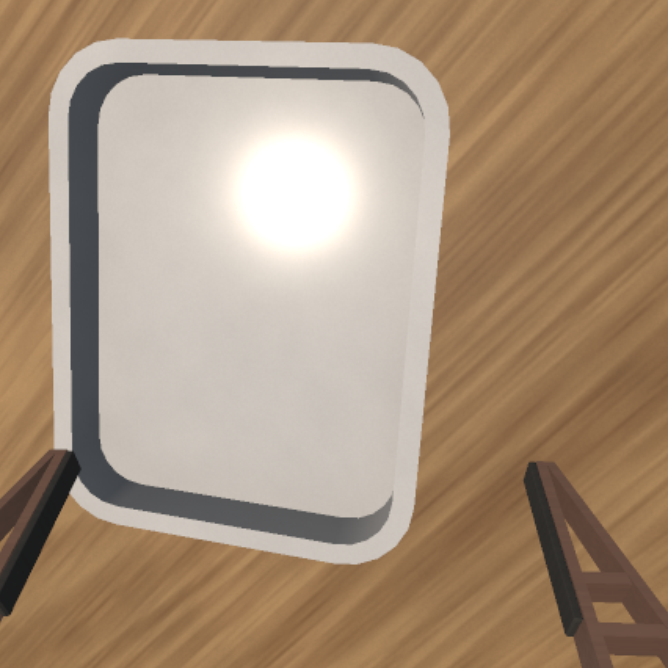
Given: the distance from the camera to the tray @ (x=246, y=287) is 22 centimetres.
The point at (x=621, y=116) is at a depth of 18 centimetres.
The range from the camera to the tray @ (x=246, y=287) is 22 centimetres.
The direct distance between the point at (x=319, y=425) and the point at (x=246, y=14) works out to 16 centimetres.
